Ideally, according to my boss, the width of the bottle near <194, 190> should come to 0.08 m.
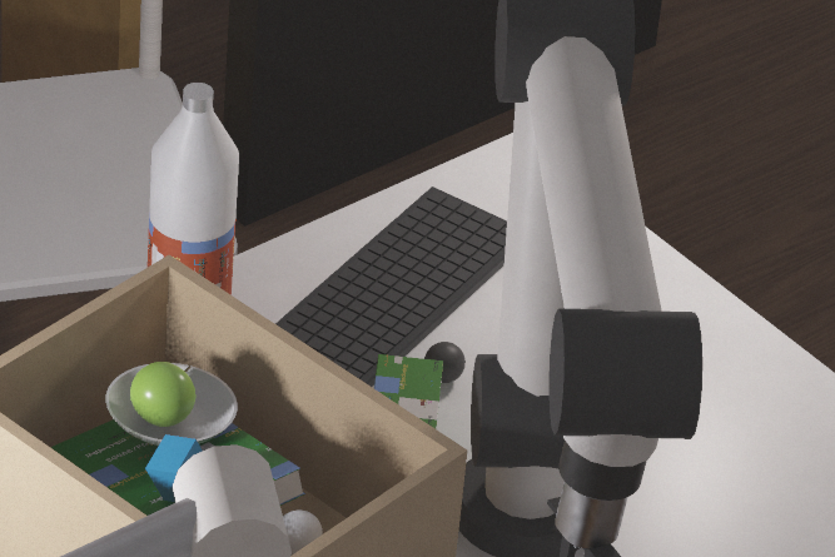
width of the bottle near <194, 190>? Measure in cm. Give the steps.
Depth ≈ 392.4 cm
Endpoints: (151, 185), (237, 190)
Span in pixels = √((237 - 151)² + (190 - 185)²) = 86 px
Focal length ≈ 3920 px
Actual span = depth × span in pixels / focal length = 392.4 × 86 / 3920 = 8.6 cm
